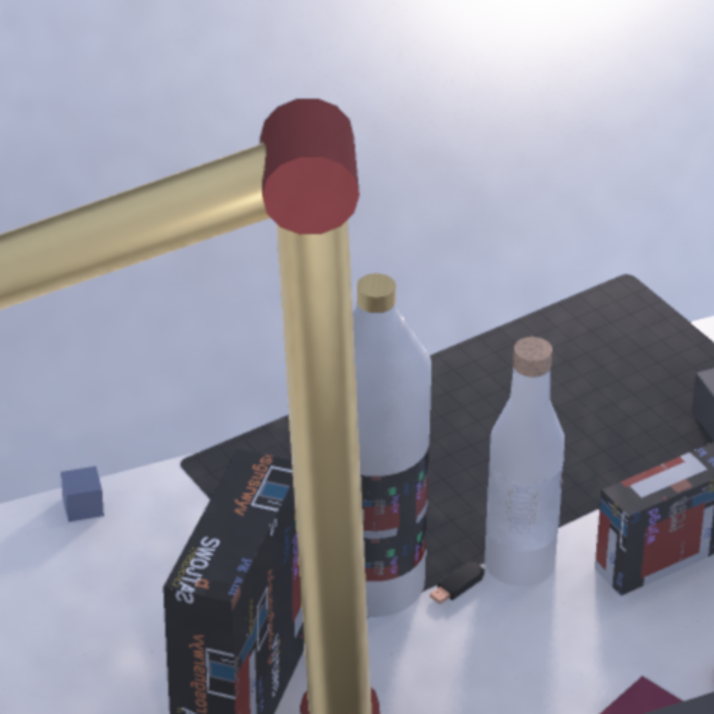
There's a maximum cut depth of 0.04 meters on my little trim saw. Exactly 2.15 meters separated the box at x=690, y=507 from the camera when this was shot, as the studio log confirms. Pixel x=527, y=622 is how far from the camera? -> The camera is 2.14 meters from pixel x=527, y=622.
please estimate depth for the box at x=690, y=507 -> It's 2.15 meters, as stated.
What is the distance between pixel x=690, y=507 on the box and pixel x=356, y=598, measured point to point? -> 0.46 meters
